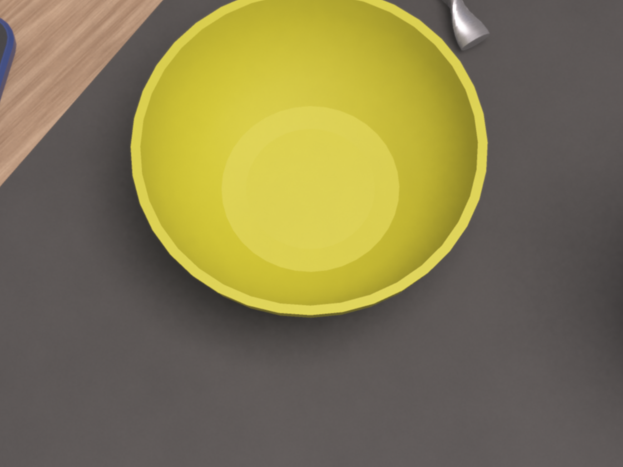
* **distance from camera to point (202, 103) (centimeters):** 59.2
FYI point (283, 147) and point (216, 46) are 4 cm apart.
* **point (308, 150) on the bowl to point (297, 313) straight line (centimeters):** 7.5
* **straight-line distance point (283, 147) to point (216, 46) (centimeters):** 4
